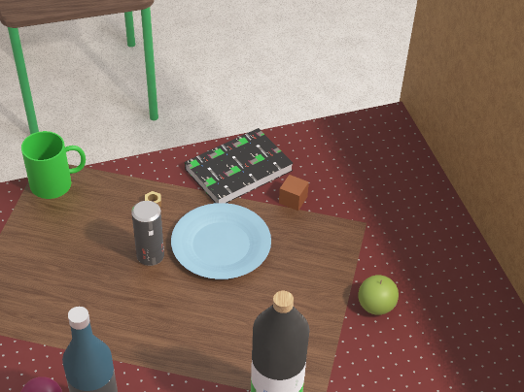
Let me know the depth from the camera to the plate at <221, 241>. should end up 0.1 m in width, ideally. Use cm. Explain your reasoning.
True size: about 19.3 cm
Opposite edges: (171, 241), (270, 241)
Apparent size = 270 - 171 = 99 px
Focal length: about 990 px
Depth = focal length * true size / apparent size = 990 * 19.3 / 99 = 193.0 cm
